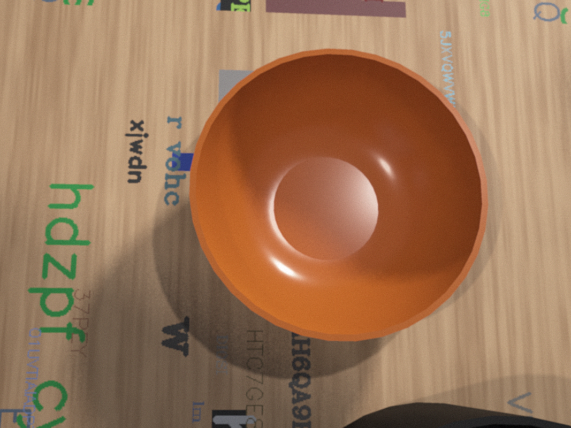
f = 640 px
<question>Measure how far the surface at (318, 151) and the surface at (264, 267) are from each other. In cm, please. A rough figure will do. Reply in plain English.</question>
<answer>7 centimeters or so.</answer>
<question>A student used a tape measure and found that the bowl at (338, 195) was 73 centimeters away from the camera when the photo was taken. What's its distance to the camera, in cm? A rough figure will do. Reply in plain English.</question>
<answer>73 centimeters.</answer>
